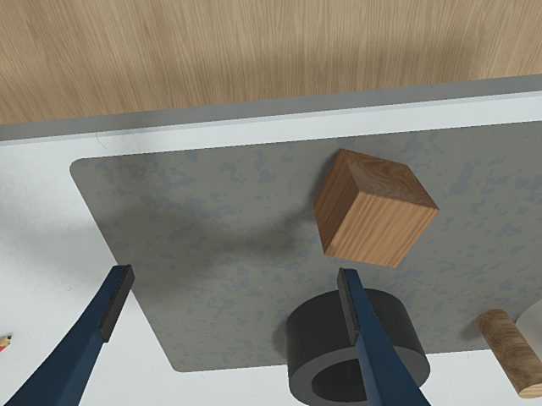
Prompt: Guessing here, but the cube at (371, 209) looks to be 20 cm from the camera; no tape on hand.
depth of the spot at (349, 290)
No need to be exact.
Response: 14 cm

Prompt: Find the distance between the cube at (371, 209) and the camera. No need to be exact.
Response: 16 cm

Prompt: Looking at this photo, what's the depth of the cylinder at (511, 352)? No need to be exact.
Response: 26 cm

